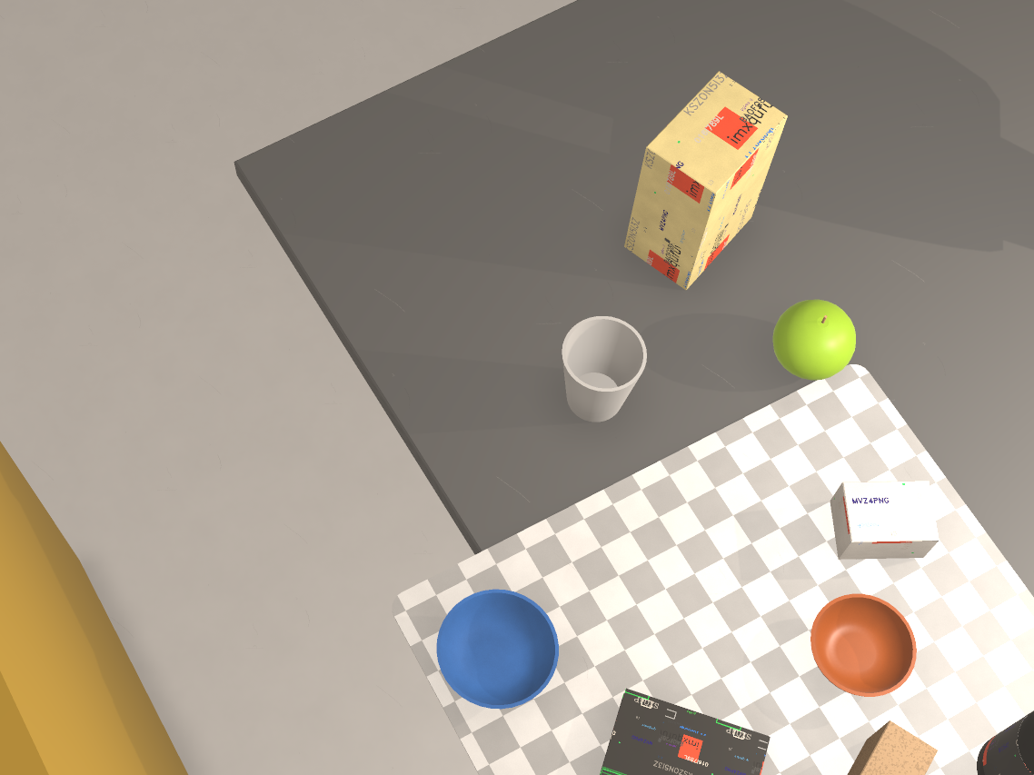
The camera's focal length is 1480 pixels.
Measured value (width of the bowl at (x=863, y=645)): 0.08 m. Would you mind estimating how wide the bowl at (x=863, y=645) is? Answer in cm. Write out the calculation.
Real span ~ 8.0 cm, as given
There's nothing to calculate: the width is 8.0 cm.
